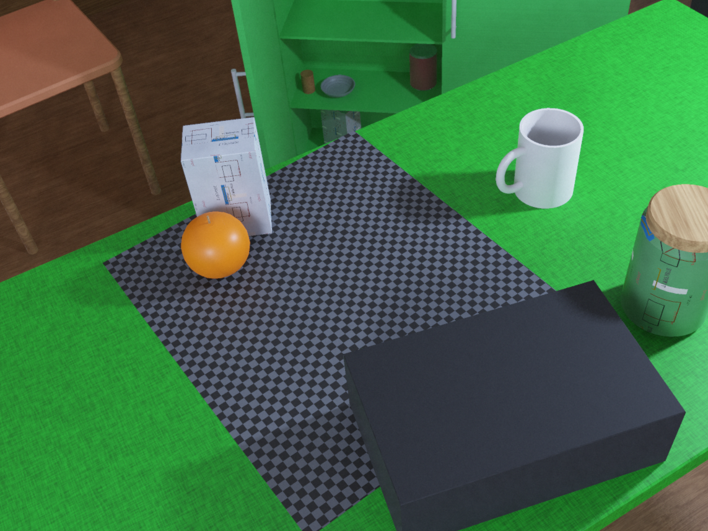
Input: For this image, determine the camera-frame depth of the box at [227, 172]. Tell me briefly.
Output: Looks like 92.7 centimeters.
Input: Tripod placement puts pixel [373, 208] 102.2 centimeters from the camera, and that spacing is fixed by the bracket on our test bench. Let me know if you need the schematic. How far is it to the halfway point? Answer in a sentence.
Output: That would be 51.1 centimeters.
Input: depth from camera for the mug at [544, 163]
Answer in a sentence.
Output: It's 95.1 centimeters away.
